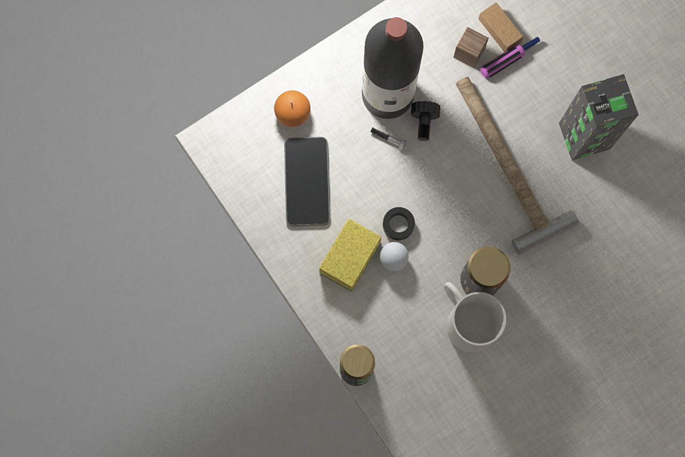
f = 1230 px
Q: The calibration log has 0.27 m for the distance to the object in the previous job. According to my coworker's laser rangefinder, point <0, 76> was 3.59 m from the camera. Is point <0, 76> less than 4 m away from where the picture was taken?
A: Yes
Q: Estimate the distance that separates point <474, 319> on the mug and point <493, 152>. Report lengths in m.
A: 0.33
